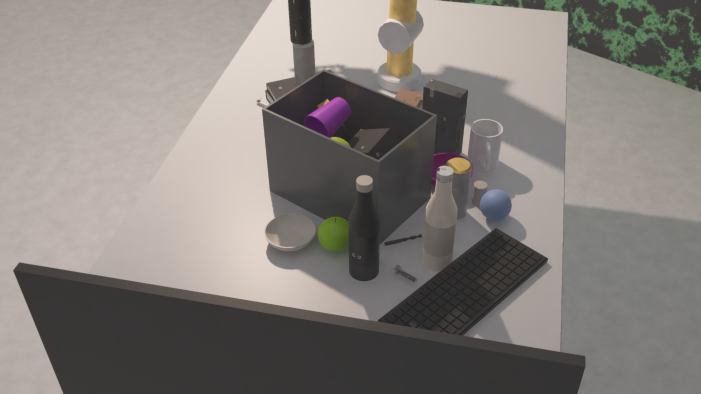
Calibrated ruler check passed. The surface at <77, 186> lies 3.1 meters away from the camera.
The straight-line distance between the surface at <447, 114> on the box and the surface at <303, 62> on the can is 0.39 meters.
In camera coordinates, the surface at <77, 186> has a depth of 3.1 meters.
